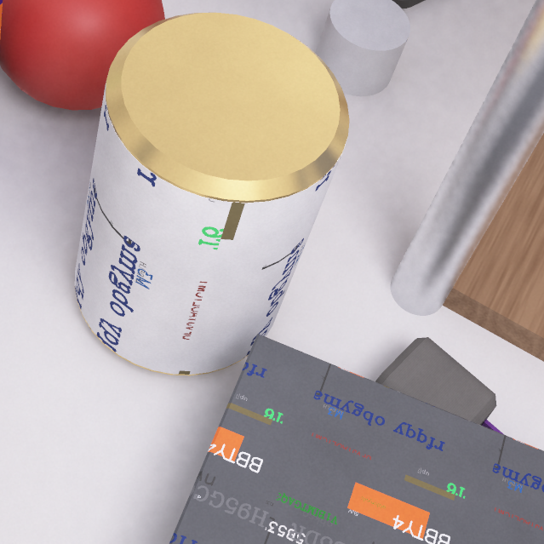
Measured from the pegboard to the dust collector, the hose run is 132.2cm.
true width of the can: 7cm
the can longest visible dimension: 12.5cm
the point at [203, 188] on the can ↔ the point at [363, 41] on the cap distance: 18.3cm
